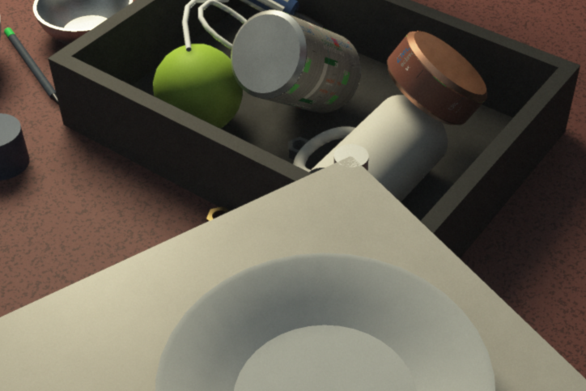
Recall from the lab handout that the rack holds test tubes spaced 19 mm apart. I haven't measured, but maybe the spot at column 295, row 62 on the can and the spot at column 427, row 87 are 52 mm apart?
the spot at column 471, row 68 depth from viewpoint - 864 mm
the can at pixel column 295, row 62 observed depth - 831 mm
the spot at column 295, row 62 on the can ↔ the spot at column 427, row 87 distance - 111 mm
